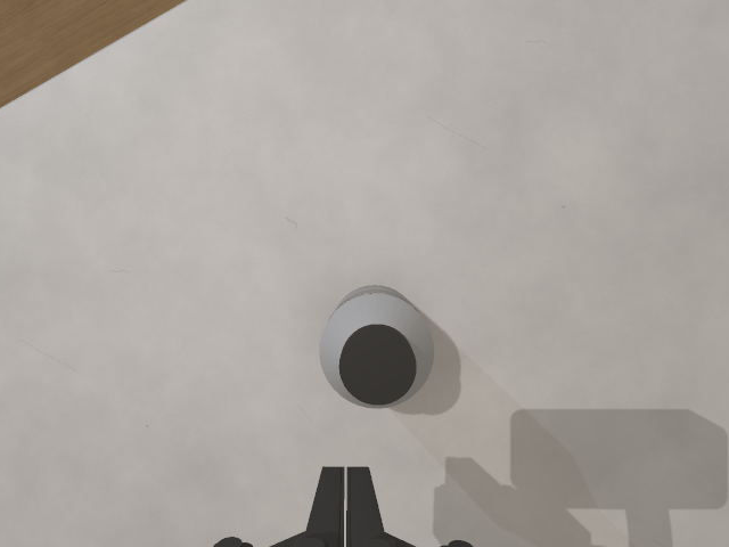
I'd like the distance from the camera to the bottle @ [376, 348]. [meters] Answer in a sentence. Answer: The distance between the lens and the bottle @ [376, 348] is 0.209m.
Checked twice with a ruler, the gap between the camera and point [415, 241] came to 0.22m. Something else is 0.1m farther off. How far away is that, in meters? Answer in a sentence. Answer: That comes to 0.32m.
